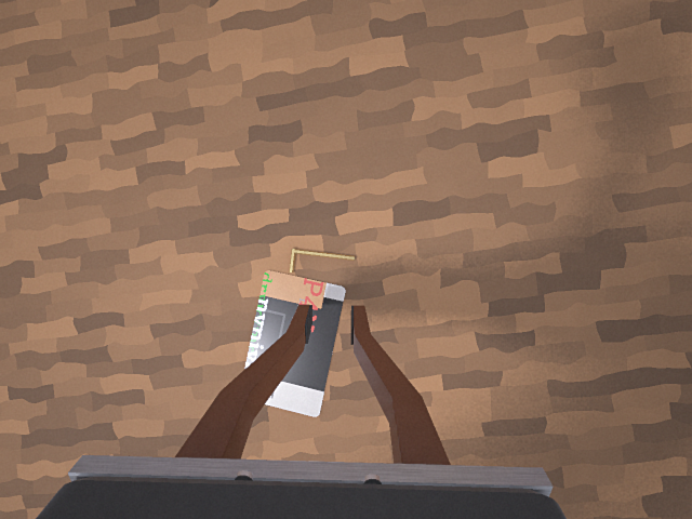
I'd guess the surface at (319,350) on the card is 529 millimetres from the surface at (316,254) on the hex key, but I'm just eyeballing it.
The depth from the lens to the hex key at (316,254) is 205 millimetres.
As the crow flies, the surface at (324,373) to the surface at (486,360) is 101 millimetres.
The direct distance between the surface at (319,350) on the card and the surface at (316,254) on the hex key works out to 62 millimetres.
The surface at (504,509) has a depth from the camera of 77 millimetres.
